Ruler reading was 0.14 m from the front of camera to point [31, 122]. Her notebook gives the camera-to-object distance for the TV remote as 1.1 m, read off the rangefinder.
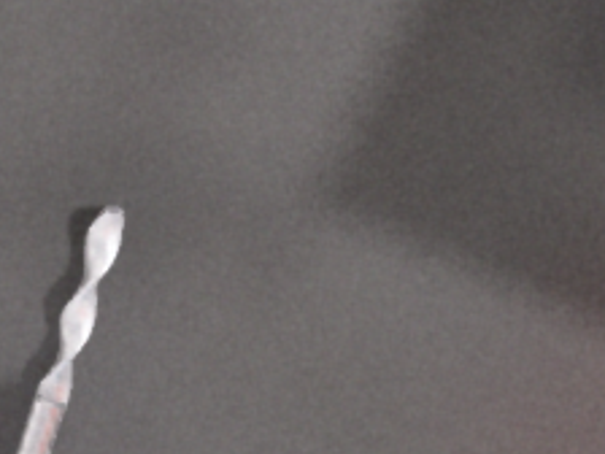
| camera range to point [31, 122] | 0.14 m |
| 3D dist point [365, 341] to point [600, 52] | 0.07 m |
